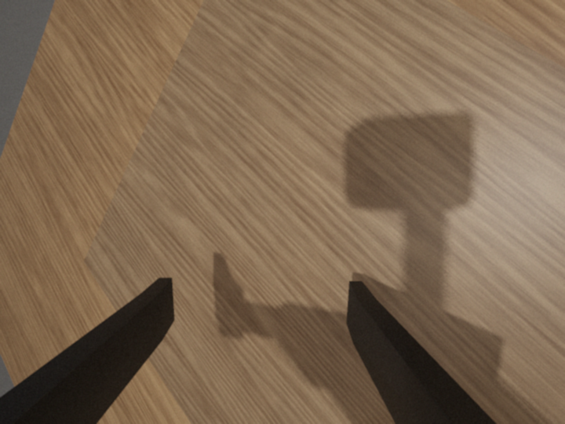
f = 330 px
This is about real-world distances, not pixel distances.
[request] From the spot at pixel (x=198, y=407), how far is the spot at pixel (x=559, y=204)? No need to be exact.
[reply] 26 cm
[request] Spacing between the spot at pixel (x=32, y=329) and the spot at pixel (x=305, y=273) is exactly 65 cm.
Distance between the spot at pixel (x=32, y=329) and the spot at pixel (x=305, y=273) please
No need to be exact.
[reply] 65 cm
